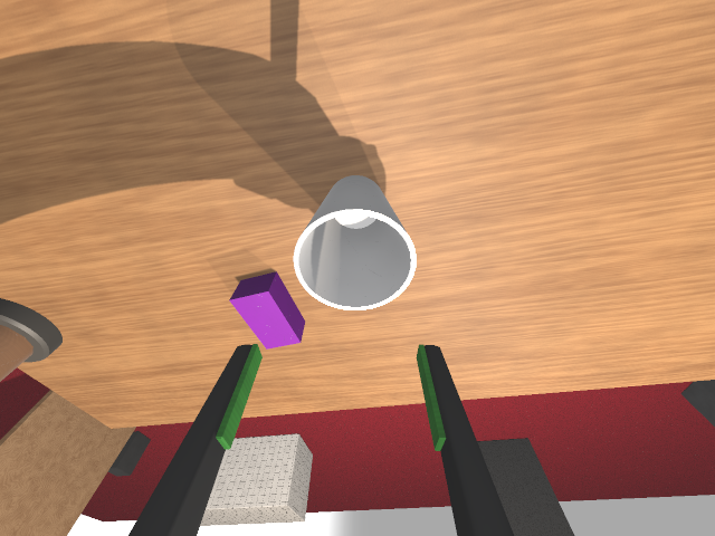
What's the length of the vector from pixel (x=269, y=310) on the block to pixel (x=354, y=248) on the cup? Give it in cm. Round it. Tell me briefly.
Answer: Estimated: 11 cm.
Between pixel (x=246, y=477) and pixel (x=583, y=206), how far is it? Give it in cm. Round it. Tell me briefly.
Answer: Roughly 260 cm.
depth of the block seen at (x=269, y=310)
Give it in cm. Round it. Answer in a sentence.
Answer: The depth is 25 cm.
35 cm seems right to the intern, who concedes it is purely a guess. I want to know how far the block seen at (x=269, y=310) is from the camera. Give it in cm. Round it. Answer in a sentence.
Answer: That's 25 cm.
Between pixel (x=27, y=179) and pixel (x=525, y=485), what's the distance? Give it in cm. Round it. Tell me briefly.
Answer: approx 289 cm
